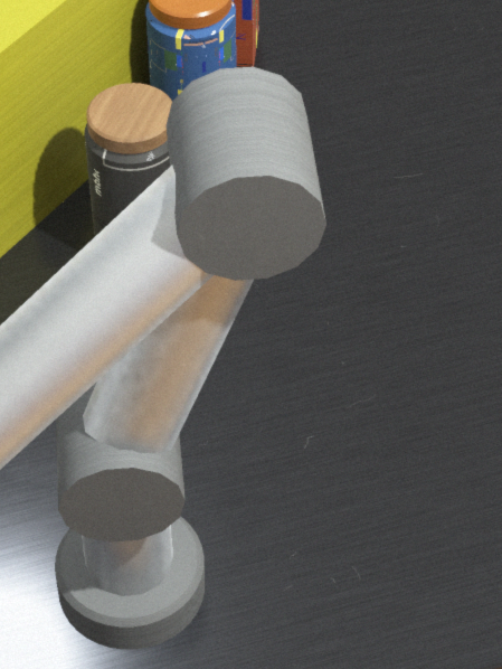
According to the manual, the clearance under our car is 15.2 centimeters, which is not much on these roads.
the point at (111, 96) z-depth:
127.9 centimeters
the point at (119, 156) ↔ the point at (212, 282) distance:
37.3 centimeters
